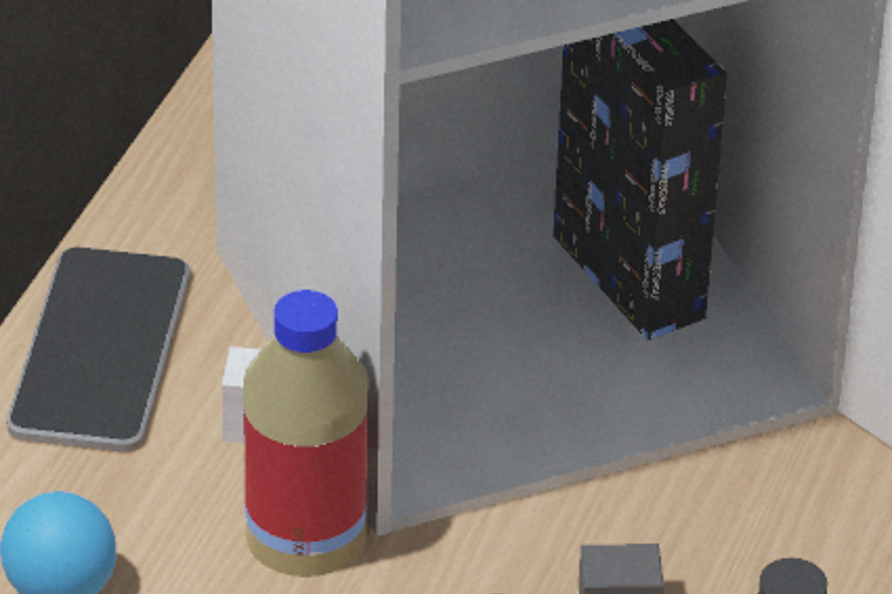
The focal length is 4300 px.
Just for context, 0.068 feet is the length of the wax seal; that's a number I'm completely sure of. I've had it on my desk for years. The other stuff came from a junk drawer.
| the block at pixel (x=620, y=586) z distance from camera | 6.8 feet. |
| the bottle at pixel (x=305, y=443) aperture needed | 0.2 feet. |
